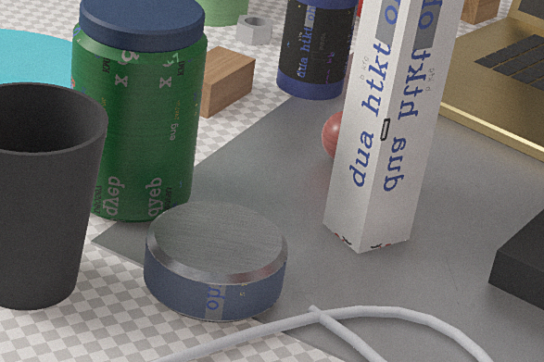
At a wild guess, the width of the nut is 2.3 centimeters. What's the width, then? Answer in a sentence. In reality, the nut is 3.1 centimeters wide.
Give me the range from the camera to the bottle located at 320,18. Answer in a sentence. The depth of the bottle located at 320,18 is 86.1 centimeters.
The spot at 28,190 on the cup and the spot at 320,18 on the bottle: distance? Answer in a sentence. The 3D distance between the spot at 28,190 on the cup and the spot at 320,18 on the bottle comes to 36.6 centimeters.
